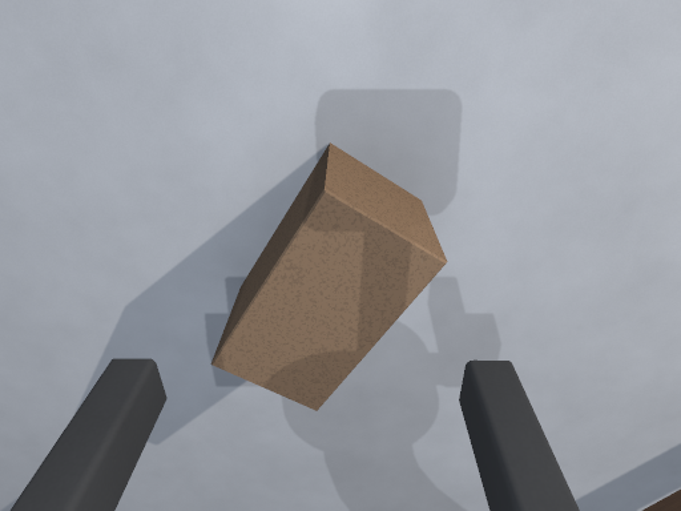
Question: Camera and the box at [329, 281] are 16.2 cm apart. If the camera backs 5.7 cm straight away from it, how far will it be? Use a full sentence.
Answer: That comes to 21.9 cm.

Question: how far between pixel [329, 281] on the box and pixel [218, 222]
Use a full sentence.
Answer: A string stretched from pixel [329, 281] on the box to pixel [218, 222] would measure 8.6 cm.

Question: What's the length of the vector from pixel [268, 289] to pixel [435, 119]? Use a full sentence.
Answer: A string stretched from pixel [268, 289] to pixel [435, 119] would measure 10.7 cm.

